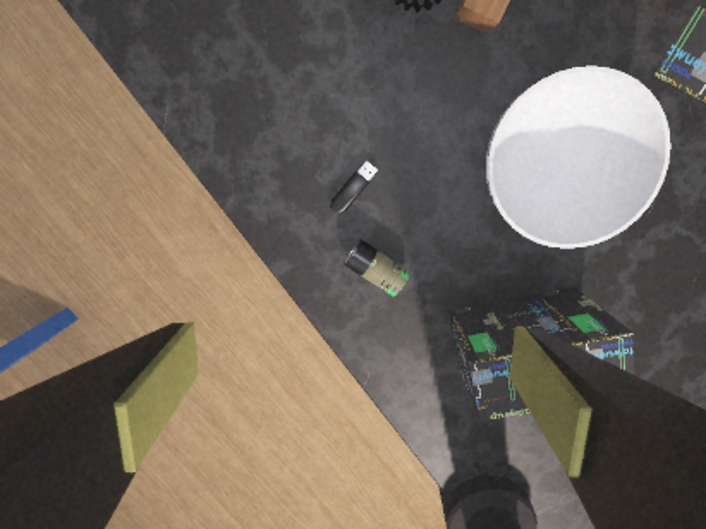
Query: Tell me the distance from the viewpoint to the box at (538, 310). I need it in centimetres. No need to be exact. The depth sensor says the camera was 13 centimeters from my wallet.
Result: Its depth is about 35 centimeters.
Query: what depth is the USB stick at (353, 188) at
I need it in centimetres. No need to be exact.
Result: I'd estimate 34 centimeters.
